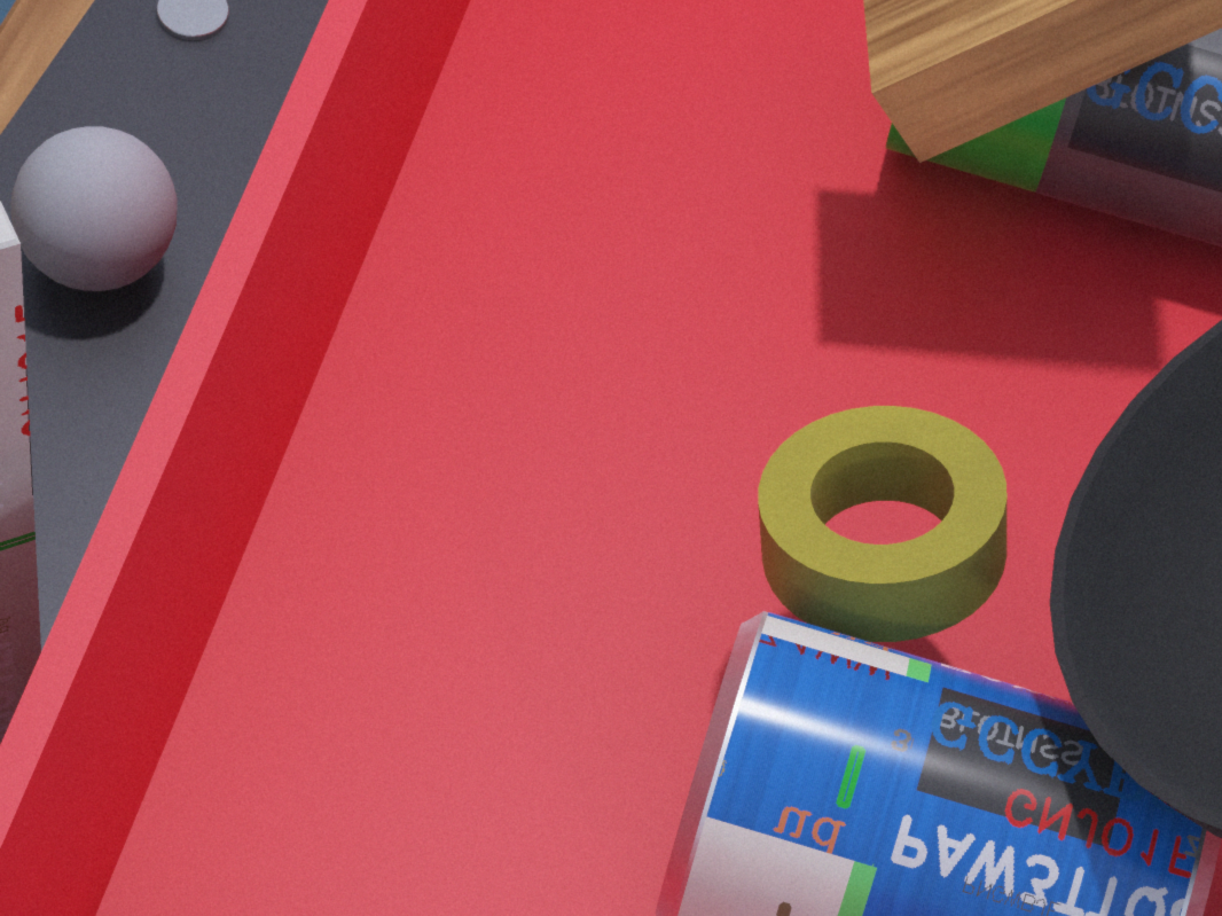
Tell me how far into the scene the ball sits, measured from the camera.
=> 84.4 cm.
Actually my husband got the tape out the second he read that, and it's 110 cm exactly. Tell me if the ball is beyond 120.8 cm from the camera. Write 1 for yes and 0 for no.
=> 0
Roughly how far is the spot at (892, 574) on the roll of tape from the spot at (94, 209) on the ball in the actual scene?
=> 28.2 cm.
